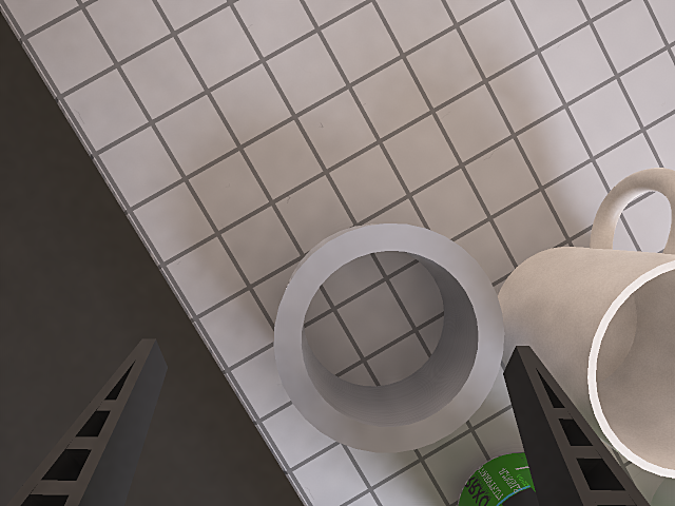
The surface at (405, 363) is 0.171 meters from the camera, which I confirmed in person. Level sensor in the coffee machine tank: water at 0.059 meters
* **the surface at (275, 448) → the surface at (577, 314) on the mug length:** 0.119 meters
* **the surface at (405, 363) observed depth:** 0.171 meters
